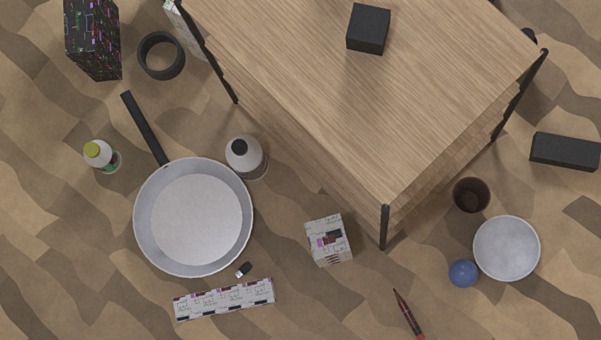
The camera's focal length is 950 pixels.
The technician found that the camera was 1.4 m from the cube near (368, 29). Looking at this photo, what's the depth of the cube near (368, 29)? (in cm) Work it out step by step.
Distance ≈ 140.0 cm (your figure)
There's nothing to calculate: the depth is 140.0 cm.
